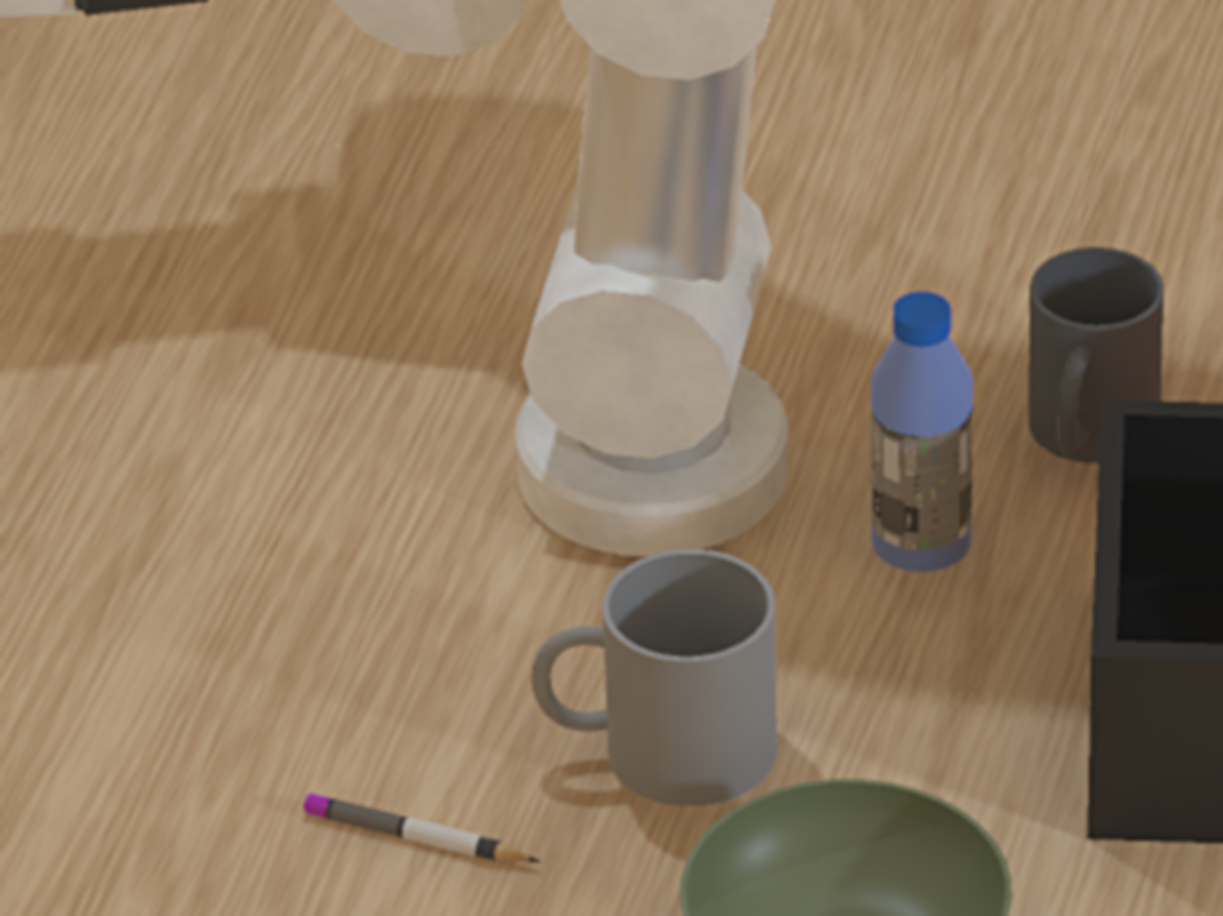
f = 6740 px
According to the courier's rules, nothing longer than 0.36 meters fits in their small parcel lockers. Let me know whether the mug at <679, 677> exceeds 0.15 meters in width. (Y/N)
N
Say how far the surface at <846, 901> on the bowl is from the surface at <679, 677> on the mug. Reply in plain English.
That's roughly 0.14 meters.
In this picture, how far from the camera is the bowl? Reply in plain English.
3.3 meters or so.
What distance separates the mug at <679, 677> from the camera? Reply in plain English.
3.3 meters, roughly.
